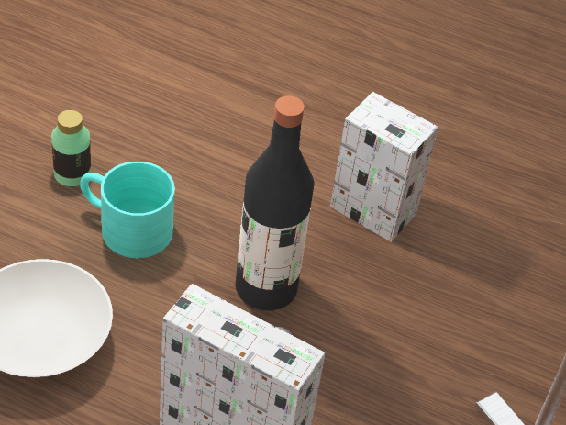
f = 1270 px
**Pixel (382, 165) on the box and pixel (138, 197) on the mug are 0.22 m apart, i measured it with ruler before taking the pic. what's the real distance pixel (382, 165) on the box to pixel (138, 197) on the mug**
0.22 m

